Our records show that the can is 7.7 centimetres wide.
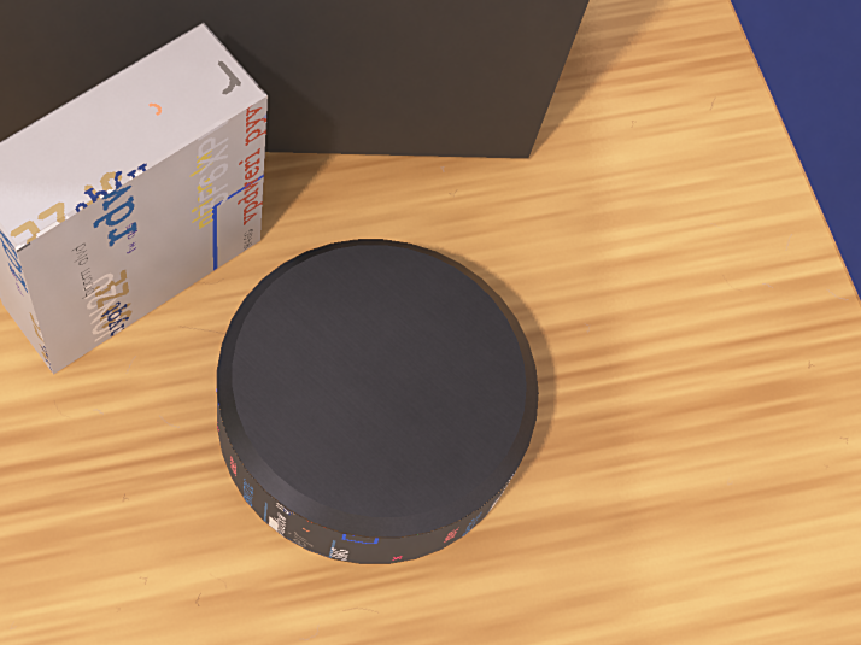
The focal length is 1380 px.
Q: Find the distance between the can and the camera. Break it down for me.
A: Real size = 7.7 cm (as stated)
Endpoints: (217, 401), (537, 401)
Apparent size = 537 - 217 = 320 px
Distance = focal length * real size / apparent size = 1380 * 7.7 / 320 = 33.2 cm
